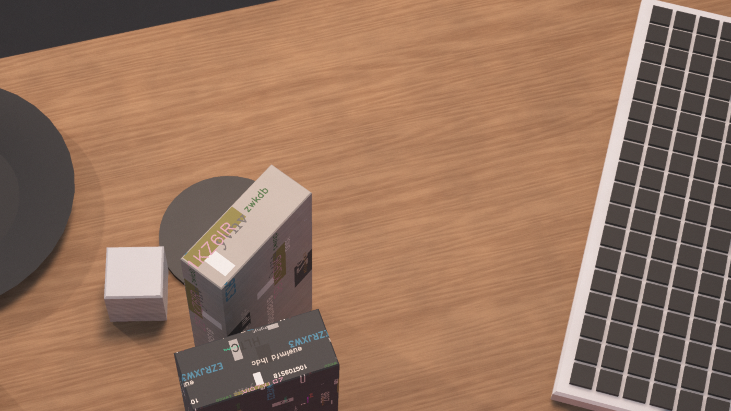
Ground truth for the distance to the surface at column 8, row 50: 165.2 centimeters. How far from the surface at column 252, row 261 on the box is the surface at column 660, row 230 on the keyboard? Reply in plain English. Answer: 24.6 centimeters
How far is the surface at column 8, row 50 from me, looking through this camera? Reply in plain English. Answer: 165.2 centimeters from the camera.
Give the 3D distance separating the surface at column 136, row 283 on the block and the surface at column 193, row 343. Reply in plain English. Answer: 4.5 centimeters
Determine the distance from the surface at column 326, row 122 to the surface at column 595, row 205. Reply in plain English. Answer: I get 15.5 centimeters.
